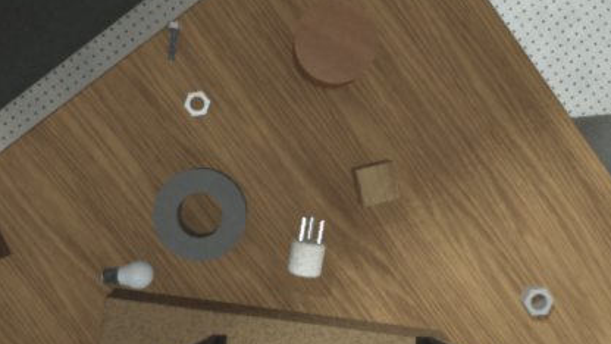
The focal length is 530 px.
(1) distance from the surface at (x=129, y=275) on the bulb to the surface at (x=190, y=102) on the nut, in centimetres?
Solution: About 12.9cm, straight-line.
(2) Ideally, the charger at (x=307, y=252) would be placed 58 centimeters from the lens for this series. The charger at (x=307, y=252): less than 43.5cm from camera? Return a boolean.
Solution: True
